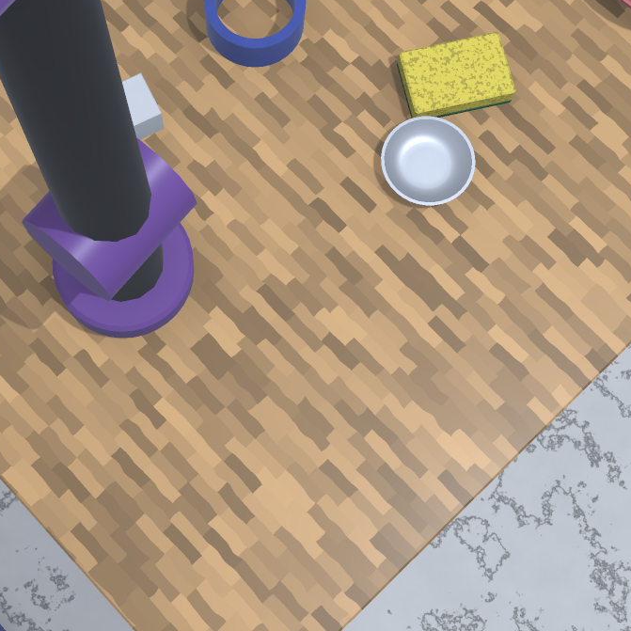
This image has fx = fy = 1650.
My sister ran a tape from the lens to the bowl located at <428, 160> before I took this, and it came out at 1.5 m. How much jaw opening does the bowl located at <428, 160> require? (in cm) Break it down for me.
Depth: about 150.0 cm (your figure)
Edge pixels: (381, 160), (474, 160)
Size in the image = 474 - 381 = 93 px
Real size = depth * size in the image / focal length = 150.0 * 93 / 1650 = 8.5 cm
